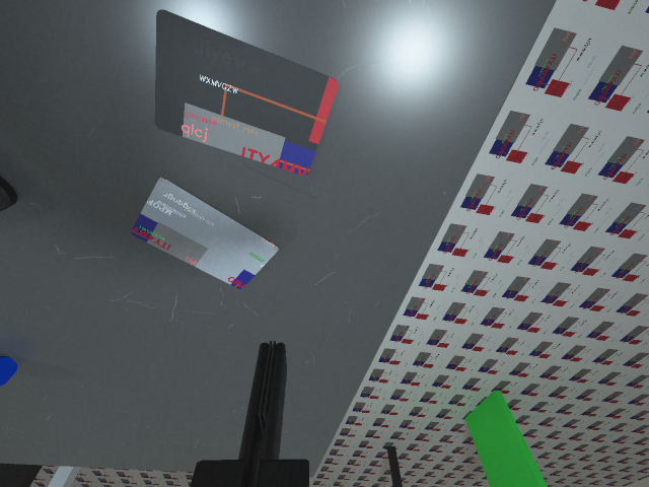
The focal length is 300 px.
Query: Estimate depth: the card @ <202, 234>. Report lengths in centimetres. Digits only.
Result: 20.2
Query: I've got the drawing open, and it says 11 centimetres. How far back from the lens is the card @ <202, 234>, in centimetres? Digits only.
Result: 11
